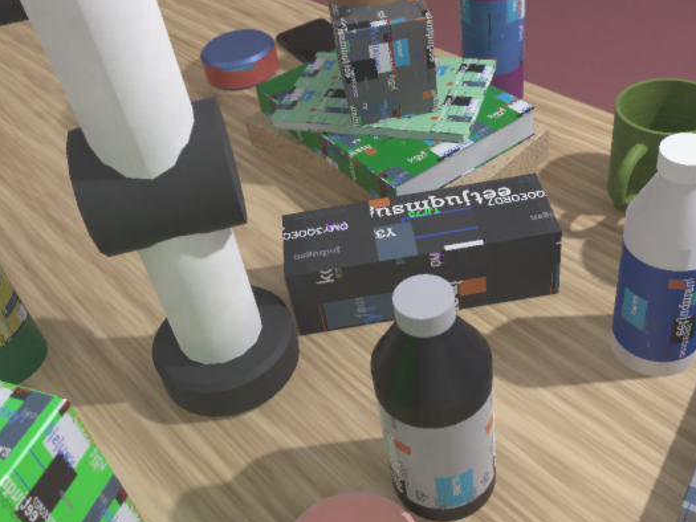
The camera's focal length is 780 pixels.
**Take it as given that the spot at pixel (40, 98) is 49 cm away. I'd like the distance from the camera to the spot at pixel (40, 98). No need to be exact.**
From what you told me, 49 cm.

